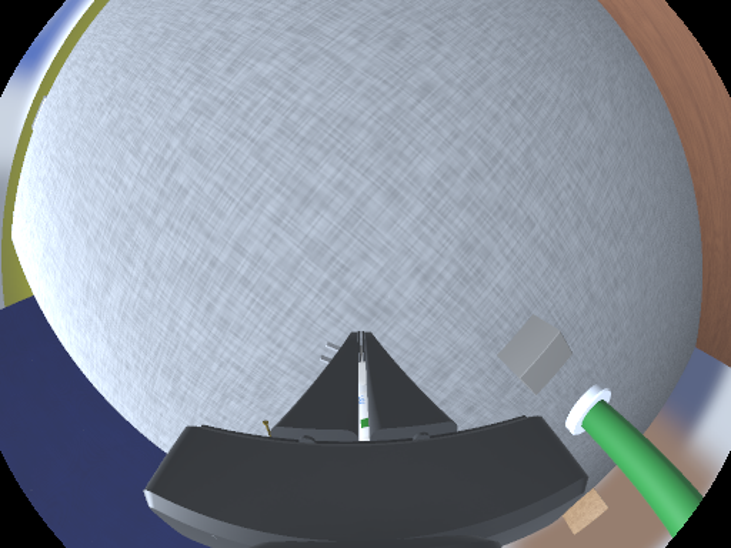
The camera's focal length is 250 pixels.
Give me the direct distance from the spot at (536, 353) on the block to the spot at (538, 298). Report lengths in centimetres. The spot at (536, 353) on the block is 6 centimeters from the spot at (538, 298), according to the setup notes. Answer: 6 centimeters.
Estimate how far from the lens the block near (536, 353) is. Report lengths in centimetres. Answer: 18.5 centimeters.
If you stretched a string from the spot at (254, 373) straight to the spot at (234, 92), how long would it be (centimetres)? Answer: 25.7 centimeters.
